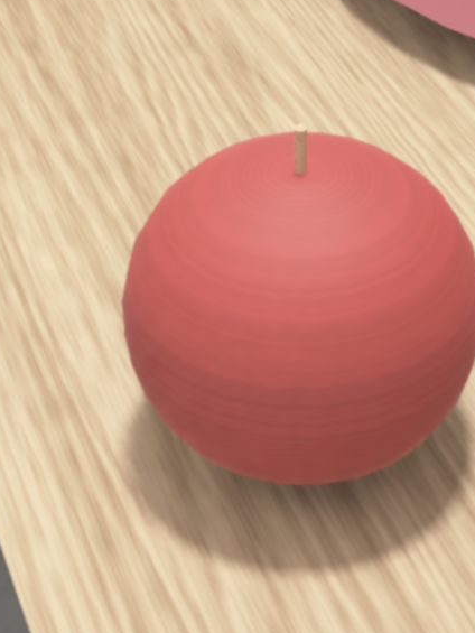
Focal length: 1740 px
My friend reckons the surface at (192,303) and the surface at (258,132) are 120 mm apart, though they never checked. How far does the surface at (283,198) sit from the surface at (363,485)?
approx. 71 mm

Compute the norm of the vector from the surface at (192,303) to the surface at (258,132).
approx. 154 mm

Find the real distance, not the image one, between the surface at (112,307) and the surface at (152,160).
approx. 64 mm

